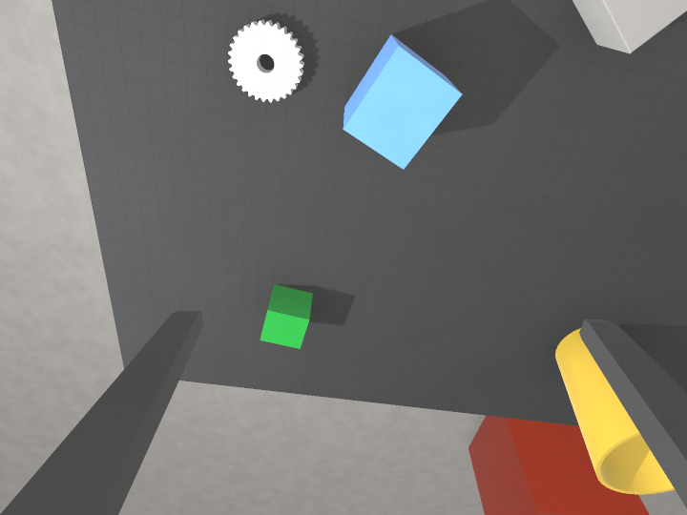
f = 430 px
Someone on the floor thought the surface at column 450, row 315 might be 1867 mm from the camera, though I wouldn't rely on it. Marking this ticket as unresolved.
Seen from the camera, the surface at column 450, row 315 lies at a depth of 370 mm.
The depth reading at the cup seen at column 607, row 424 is 301 mm.
